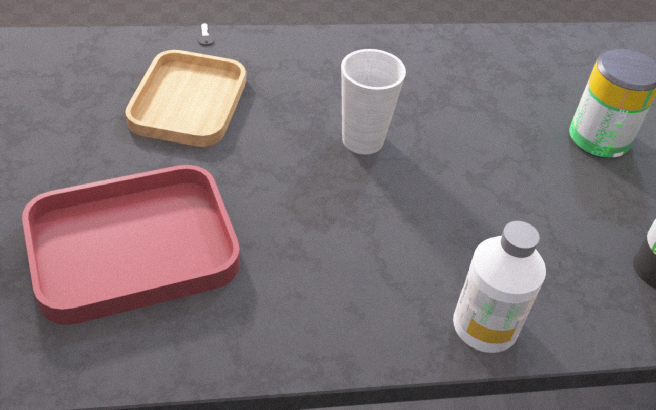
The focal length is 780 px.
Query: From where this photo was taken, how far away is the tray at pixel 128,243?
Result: about 78.4 centimetres
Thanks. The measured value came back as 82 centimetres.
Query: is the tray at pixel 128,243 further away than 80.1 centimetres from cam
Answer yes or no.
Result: yes
